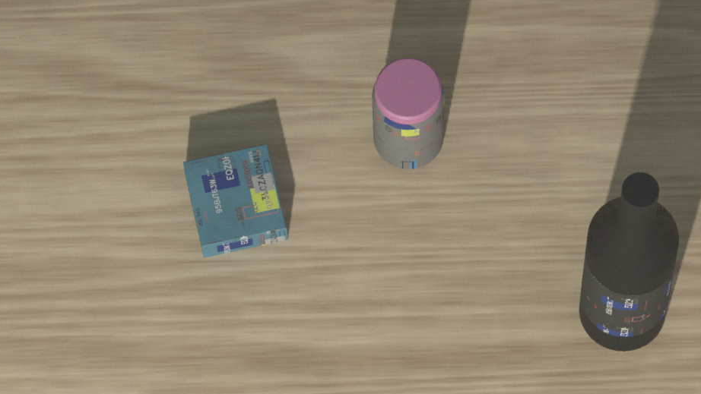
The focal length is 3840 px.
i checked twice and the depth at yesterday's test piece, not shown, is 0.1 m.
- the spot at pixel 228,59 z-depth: 3.45 m
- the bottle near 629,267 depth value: 3.16 m
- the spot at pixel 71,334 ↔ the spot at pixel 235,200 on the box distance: 0.18 m
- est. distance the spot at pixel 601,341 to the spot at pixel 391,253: 0.2 m
